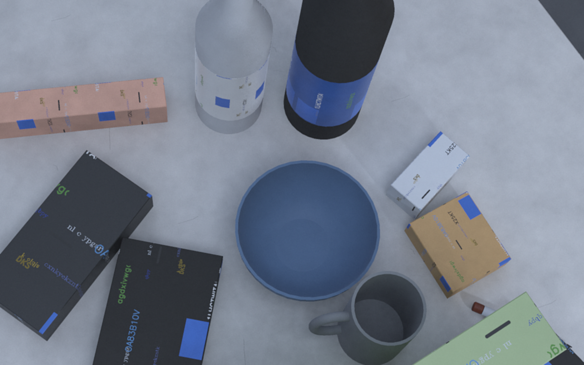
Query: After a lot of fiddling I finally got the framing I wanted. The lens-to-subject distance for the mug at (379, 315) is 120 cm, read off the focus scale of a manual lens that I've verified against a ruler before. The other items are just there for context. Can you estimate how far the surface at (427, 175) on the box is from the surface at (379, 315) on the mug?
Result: 16.5 cm.
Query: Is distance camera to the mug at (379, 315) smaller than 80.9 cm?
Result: No.
